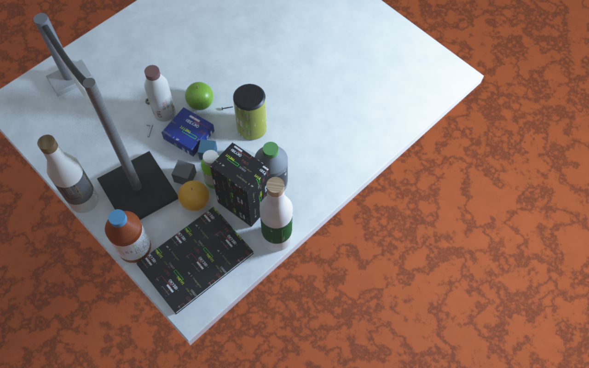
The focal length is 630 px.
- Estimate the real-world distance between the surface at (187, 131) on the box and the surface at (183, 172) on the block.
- 10.3 cm
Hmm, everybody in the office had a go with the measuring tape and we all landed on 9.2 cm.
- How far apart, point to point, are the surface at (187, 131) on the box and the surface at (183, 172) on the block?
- 9.2 cm
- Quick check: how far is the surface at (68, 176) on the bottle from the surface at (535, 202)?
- 138.9 cm
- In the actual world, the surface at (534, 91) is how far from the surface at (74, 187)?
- 157.4 cm
